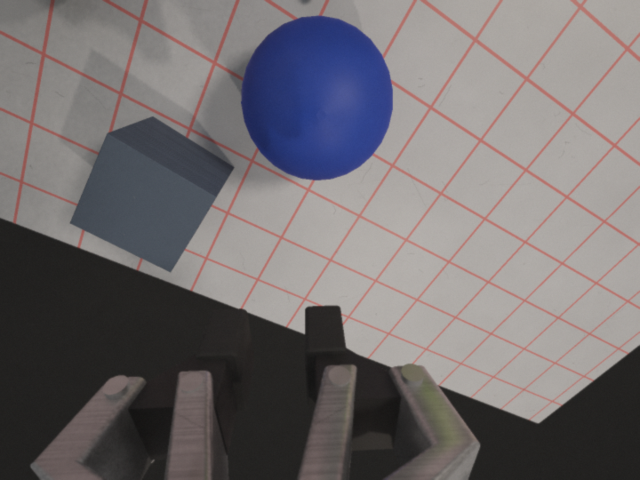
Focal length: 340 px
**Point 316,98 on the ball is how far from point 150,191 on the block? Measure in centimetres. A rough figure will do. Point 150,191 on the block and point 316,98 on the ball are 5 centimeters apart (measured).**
5

